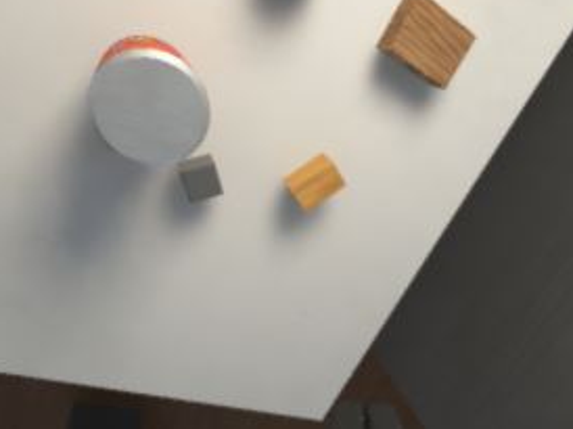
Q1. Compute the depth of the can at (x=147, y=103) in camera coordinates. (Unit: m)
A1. Seen from the camera, the can at (x=147, y=103) lies at a depth of 0.304 metres.

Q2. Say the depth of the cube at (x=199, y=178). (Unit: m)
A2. The depth at the cube at (x=199, y=178) is 0.416 metres.

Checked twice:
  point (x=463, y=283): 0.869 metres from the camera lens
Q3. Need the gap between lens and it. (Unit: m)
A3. The depth of point (x=463, y=283) is 0.869 metres.

